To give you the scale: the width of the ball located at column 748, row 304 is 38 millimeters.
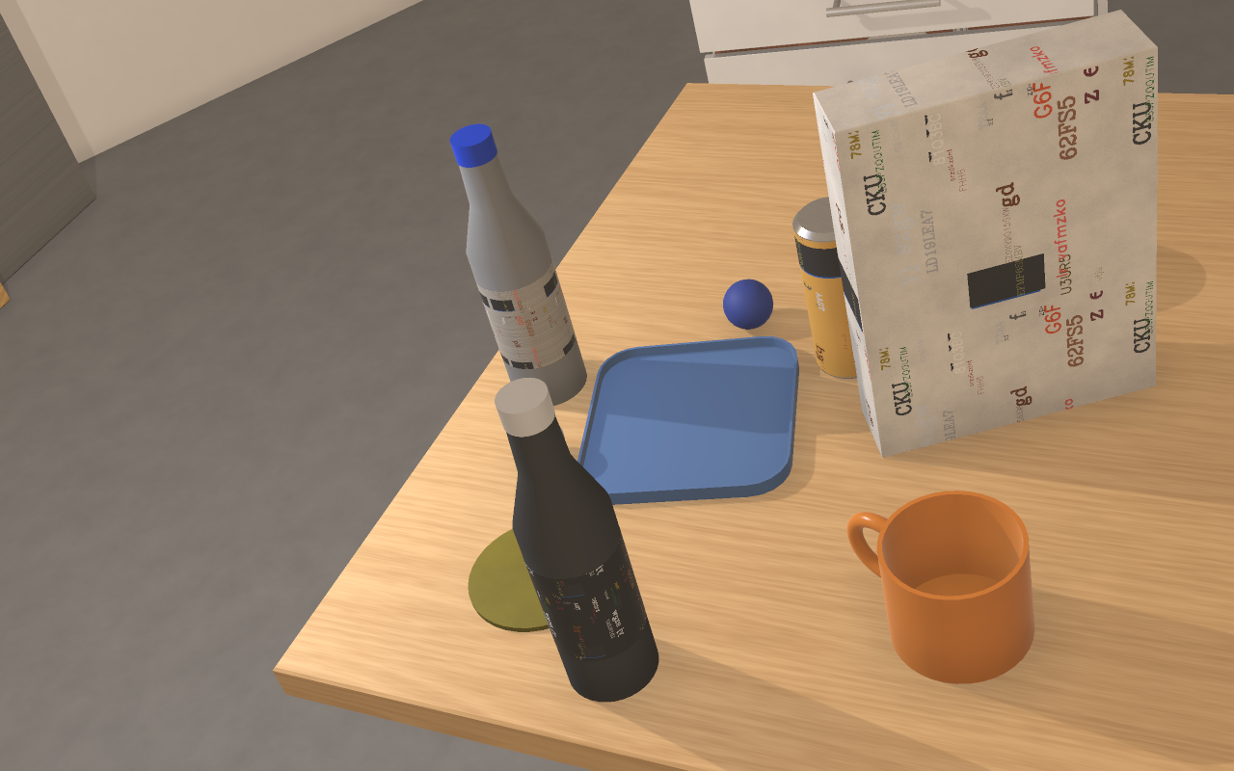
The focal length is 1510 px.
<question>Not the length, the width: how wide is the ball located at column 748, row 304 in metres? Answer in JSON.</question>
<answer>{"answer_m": 0.038}</answer>
